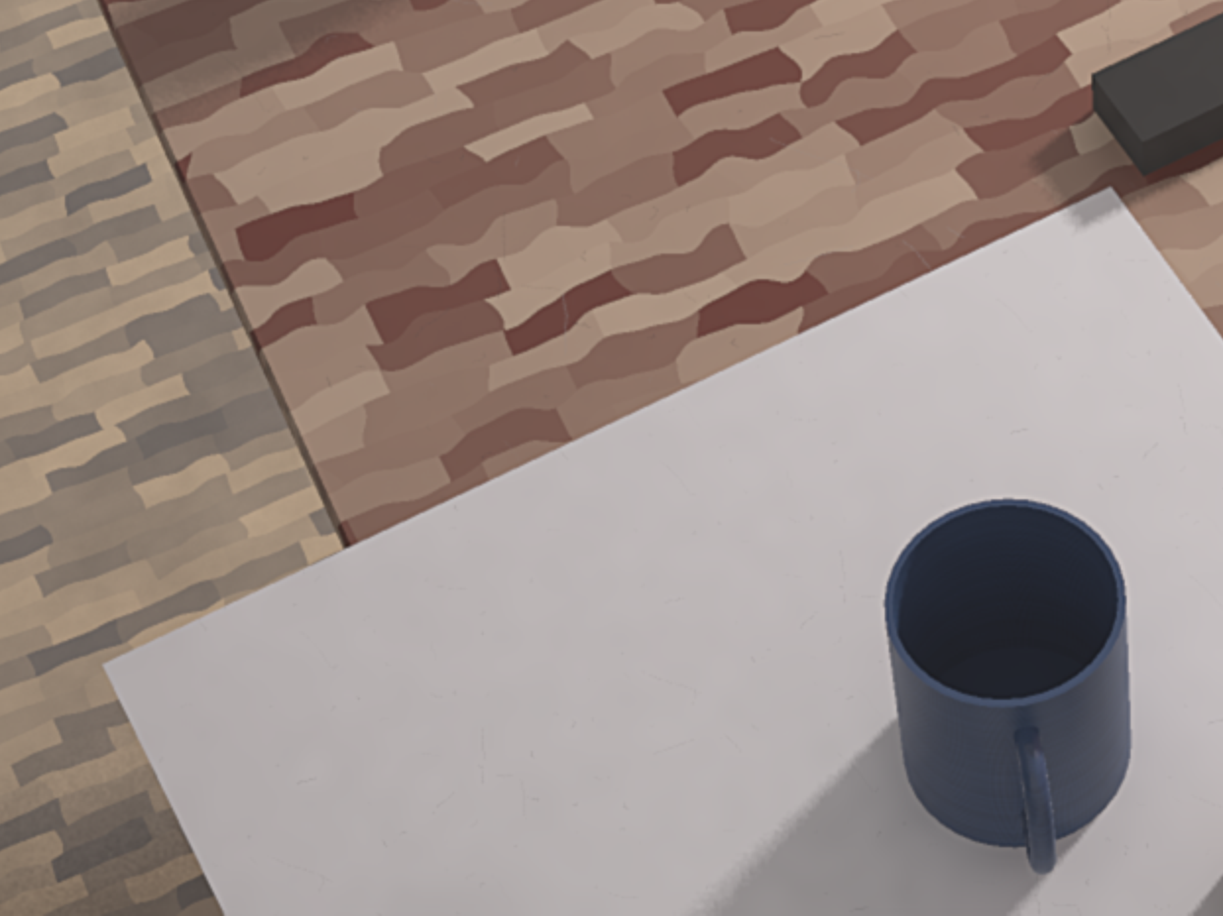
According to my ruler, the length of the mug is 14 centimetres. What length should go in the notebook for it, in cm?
14 centimetres
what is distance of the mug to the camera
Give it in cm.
160 centimetres
